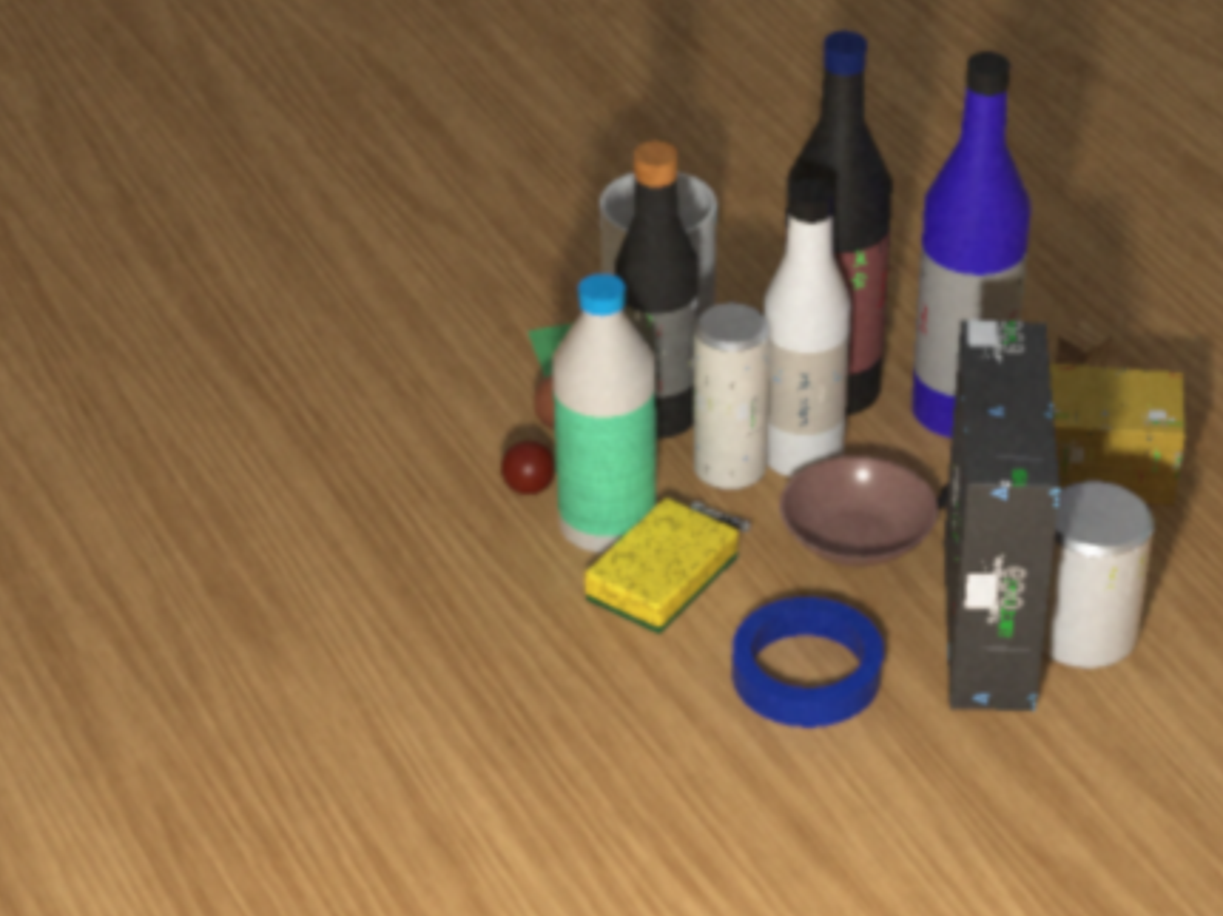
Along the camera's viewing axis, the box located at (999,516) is 187 cm out.
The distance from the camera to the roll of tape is 202 cm.
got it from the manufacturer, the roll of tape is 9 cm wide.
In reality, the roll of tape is 9 cm wide.
